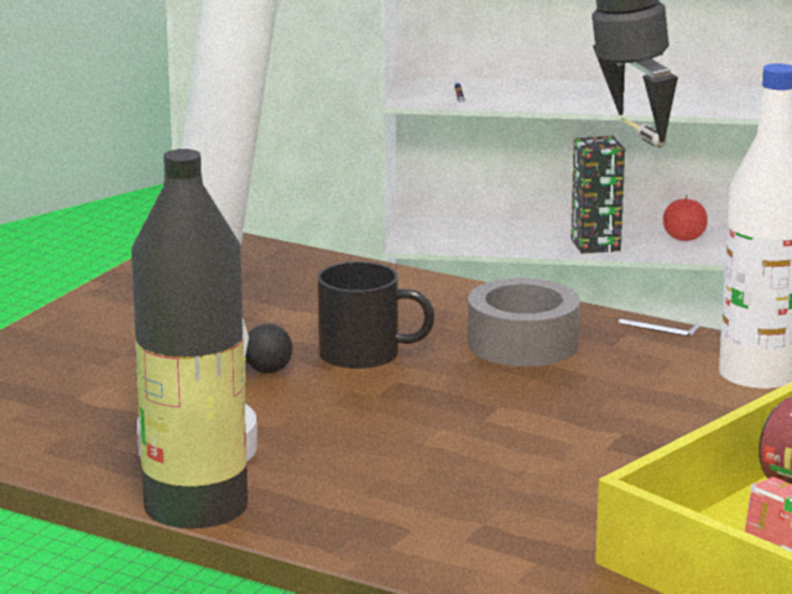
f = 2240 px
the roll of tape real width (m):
0.11
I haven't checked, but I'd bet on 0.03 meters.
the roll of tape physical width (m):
0.11
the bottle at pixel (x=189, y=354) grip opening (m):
0.09
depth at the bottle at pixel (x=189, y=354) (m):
1.79
